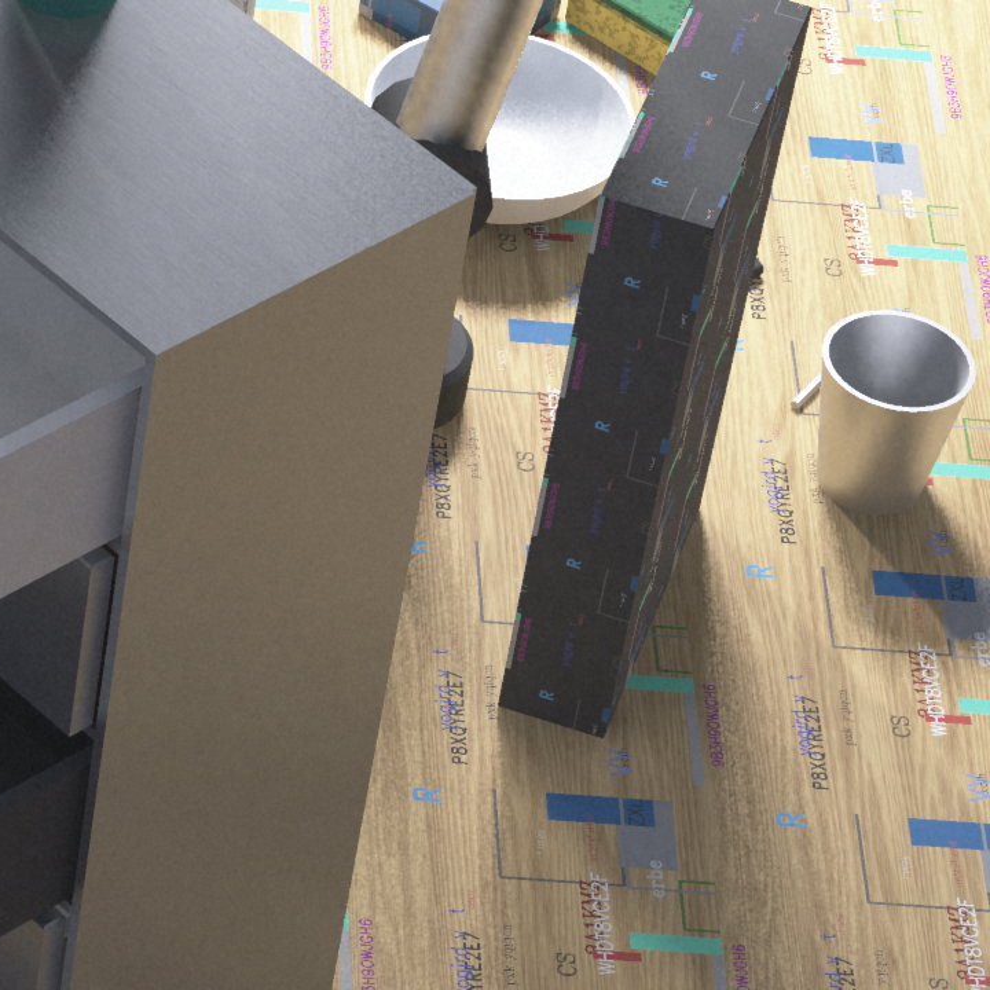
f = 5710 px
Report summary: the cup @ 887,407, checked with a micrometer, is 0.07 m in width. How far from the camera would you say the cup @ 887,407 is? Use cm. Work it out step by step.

True size = 7.0 cm (from the question)
Opposite edges: (821, 382), (945, 441)
Size in the image = √((945 - 821)² + (441 - 382)²) = 137 px
Distance = focal length × true size / size in the image = 5710 × 7.0 / 137 = 291.8 cm
